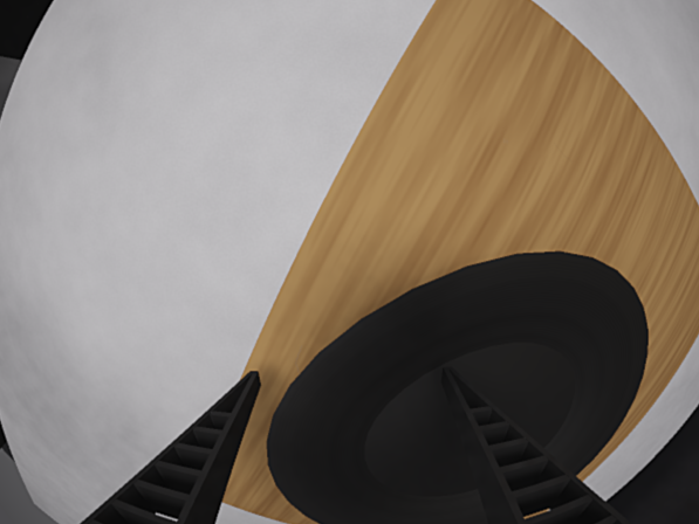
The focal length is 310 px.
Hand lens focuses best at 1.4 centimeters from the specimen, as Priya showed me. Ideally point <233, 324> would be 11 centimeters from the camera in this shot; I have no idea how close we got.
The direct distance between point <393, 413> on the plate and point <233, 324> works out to 8.6 centimeters.
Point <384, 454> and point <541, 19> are 22.8 centimeters apart.
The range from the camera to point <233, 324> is 12.6 centimeters.
